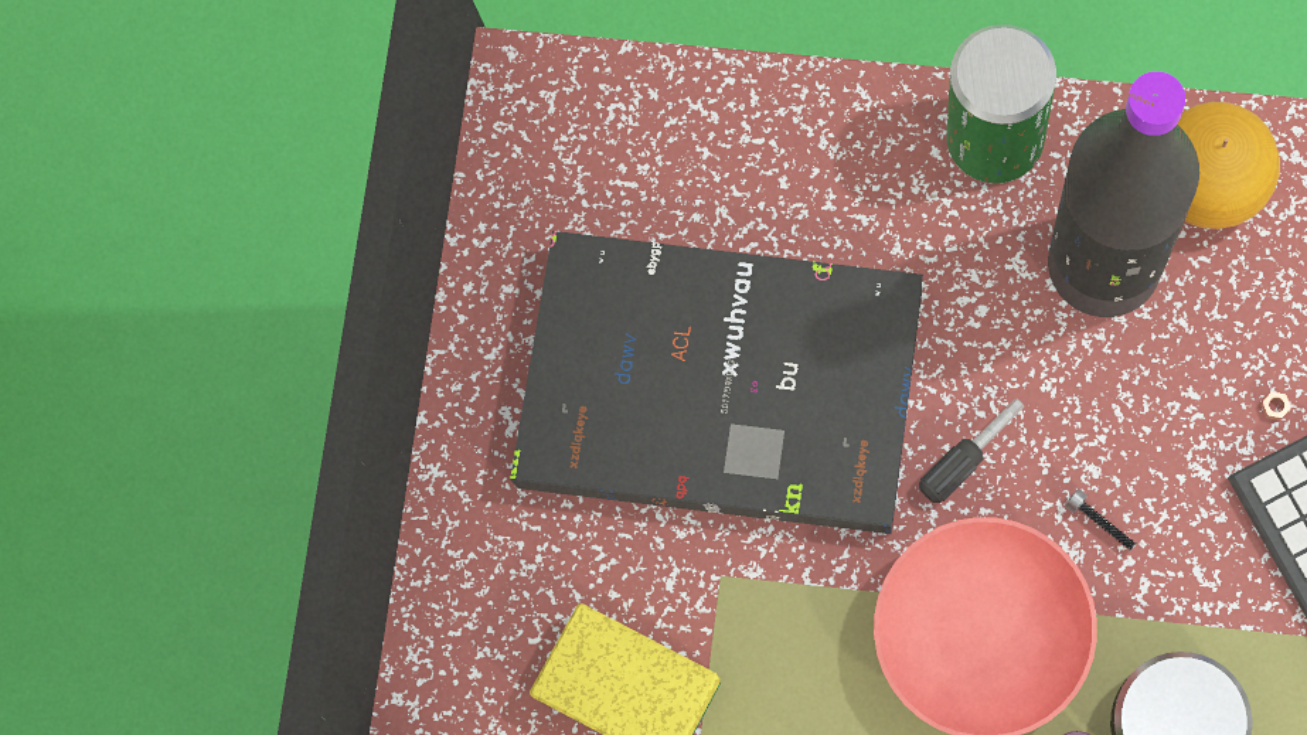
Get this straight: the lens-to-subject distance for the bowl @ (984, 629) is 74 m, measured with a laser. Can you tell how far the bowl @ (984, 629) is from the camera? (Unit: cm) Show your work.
74 m can't be right, so I'll go by the picture.
Actual span ≈ 13.9 cm
Edges: (906, 549), (1064, 707)
Span in the image = √((1064 − 906)² + (707 − 549)²) = 223 px
Focal length ≈ 2160 px
Distance from the camera = focal length × actual span / span in the image = 2160 × 13.9 / 223 = 134.6 cm
